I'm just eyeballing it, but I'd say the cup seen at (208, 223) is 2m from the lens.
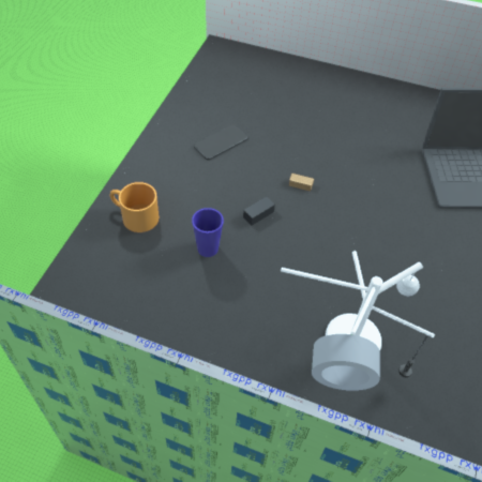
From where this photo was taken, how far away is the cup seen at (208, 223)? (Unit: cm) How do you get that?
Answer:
True span ≈ 11.2 cm
Opposite edges: (207, 208), (207, 256)
Apparent span = 256 - 208 = 48 px
Focal length ≈ 590 px
Depth = focal length · true span / apparent span = 590 · 11.2 / 48 = 137.7 cm
